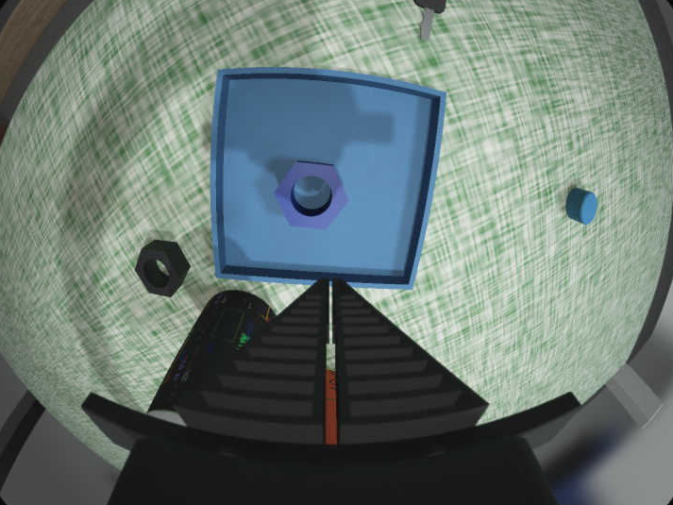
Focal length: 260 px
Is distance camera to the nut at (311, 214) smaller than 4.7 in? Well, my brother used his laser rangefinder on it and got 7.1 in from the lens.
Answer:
No
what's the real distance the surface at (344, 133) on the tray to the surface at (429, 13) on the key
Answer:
Straight line: 5.3 in.
